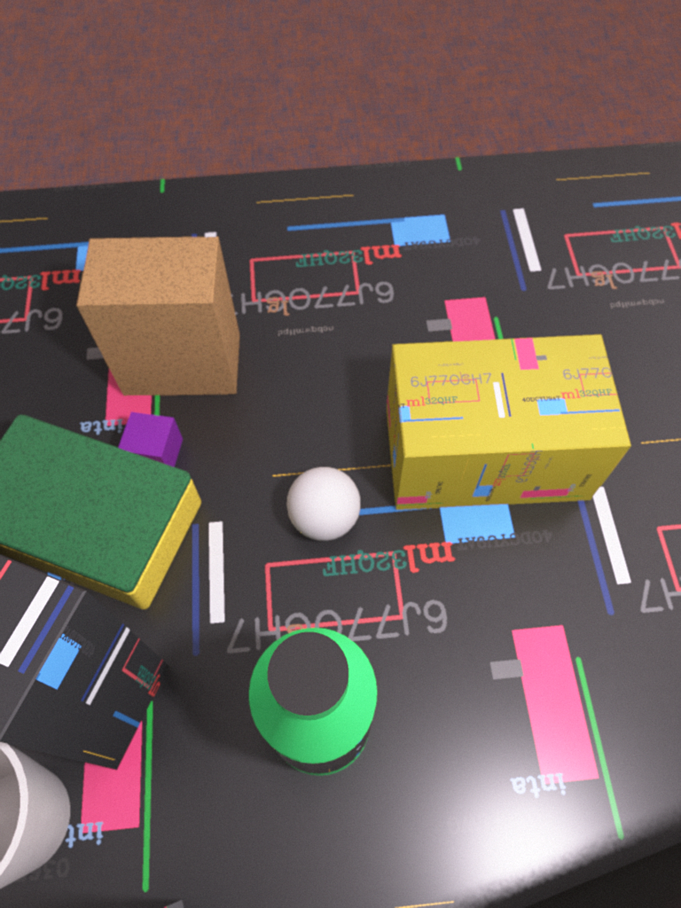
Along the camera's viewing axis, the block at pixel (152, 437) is 17.2 in out.
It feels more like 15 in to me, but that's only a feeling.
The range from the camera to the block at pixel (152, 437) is 17.2 in.
